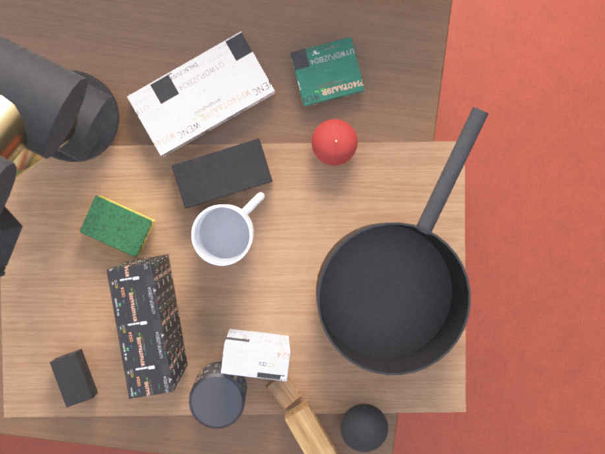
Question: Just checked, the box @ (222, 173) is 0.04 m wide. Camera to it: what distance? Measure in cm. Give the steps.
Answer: Physical size ≈ 4.0 cm (from the question)
Edge pixels: (215, 151), (228, 194)
Size in the image = √((228 - 215)² + (194 - 151)²) = 45 px
Focal length ≈ 1050 px
Depth = focal length × physical size / size in the image = 1050 × 4.0 / 45 = 93.3 cm
